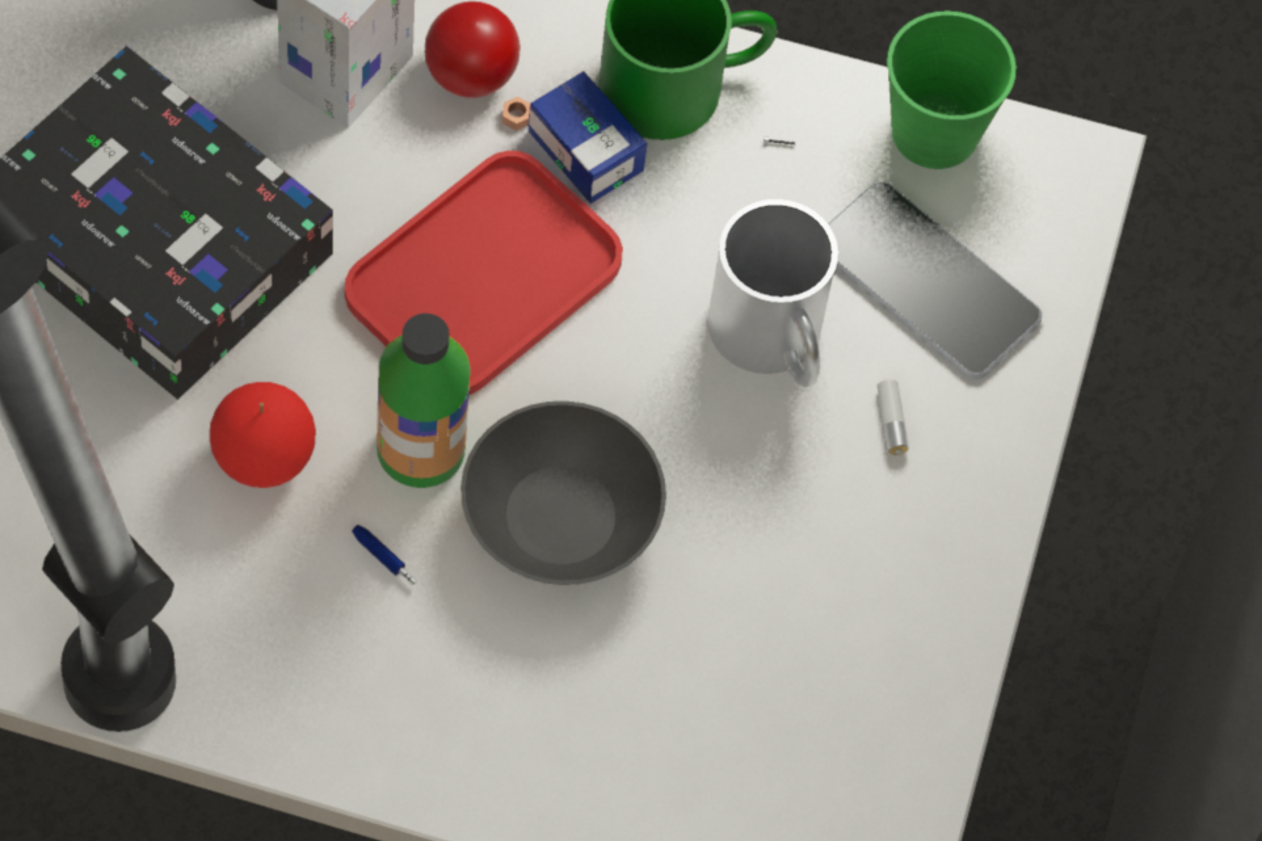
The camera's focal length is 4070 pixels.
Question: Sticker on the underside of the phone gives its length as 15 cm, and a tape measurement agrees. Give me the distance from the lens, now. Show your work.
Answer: Physical size = 15.0 cm (from the question)
Opposite edges: (844, 209), (1011, 349)
Size in pixels = sqrt((1011 - 844)^2 + (349 - 209)^2) = 218 px
Depth = focal length * physical size / size in pixels = 4070 * 15.0 / 218 = 280.0 cm
